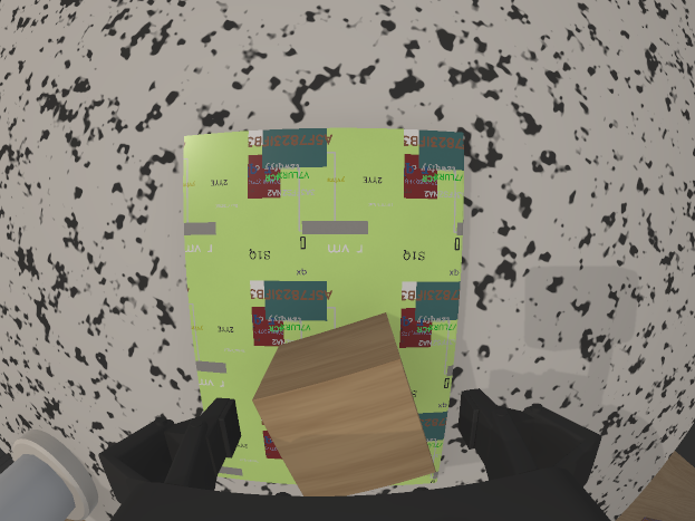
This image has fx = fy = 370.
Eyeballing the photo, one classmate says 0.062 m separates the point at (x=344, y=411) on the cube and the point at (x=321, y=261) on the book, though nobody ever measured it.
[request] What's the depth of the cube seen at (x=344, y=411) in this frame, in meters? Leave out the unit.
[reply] 0.124
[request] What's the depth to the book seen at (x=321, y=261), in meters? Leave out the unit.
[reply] 0.172
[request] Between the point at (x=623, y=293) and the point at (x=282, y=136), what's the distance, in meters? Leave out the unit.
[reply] 0.22
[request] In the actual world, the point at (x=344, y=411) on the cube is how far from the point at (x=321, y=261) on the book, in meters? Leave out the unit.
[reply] 0.073
